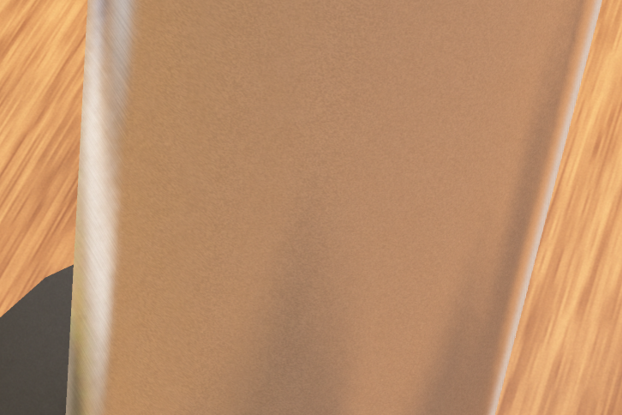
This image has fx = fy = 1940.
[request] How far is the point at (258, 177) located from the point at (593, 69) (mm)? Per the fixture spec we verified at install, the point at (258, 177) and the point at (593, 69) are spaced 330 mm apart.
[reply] 330
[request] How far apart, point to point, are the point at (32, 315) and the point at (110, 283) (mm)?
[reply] 66
